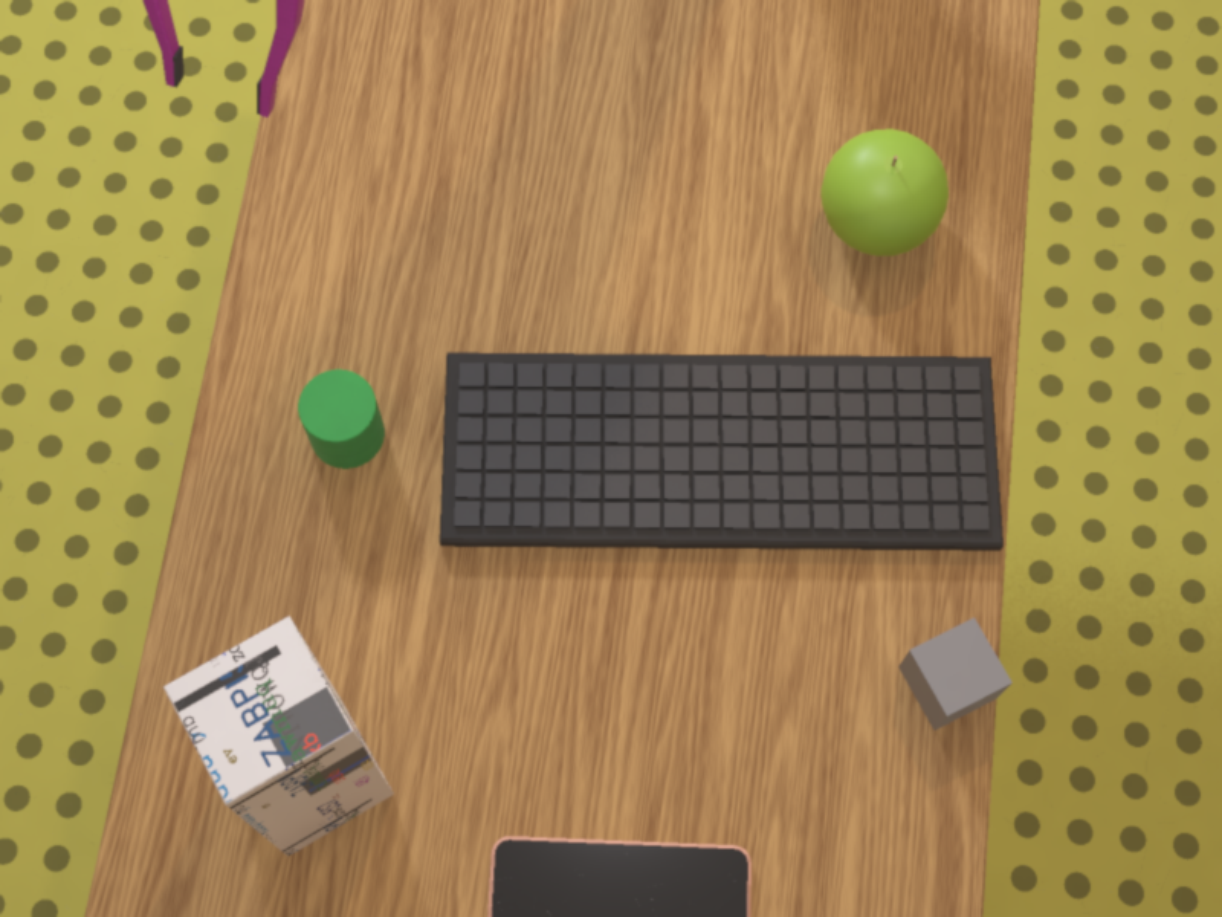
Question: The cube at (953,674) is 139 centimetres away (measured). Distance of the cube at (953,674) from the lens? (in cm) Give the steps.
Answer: Depth = 139.0 cm (as stated)
So the depth is 139.0 cm.
